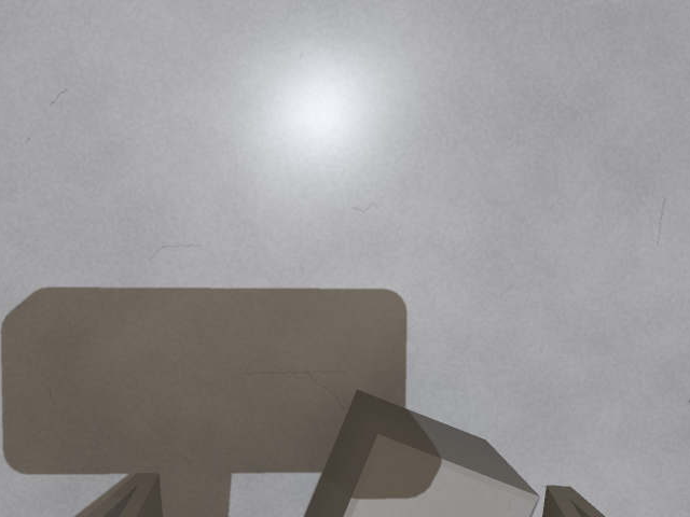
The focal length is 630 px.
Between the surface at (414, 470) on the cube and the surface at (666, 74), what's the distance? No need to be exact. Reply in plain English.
Around 9 cm, point to point.

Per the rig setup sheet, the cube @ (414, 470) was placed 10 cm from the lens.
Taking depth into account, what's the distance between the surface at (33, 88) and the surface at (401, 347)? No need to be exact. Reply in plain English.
I get 9 cm.

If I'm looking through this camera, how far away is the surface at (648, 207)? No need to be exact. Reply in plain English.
It's 13 cm away.

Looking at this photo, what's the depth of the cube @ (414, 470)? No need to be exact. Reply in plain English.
That's 10 cm.

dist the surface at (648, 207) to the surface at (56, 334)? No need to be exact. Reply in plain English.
I get 12 cm.

